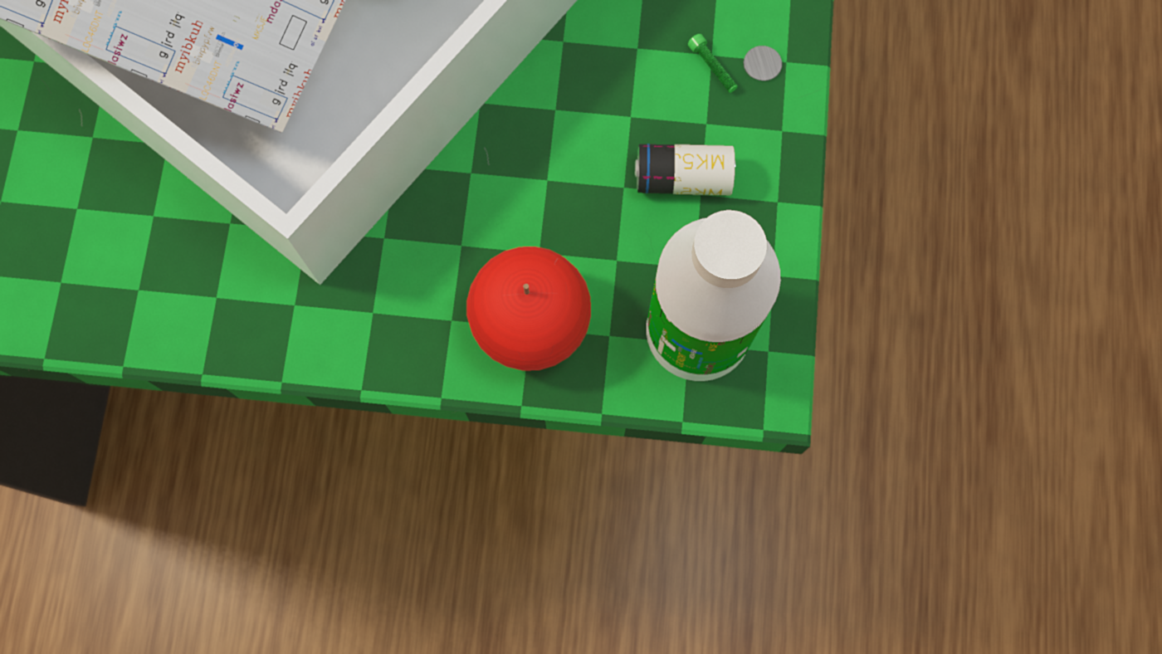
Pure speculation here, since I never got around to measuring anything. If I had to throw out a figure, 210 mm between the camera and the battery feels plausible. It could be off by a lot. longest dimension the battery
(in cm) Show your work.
Distance ≈ 63.8 cm
Edges: (635, 168), (734, 170)
Span in pixels = √((734 − 635)² + (170 − 168)²) = 99 px
Focal length ≈ 1220 px
True span = distance × span in pixels / focal length = 63.8 × 99 / 1220 = 5.2 cm
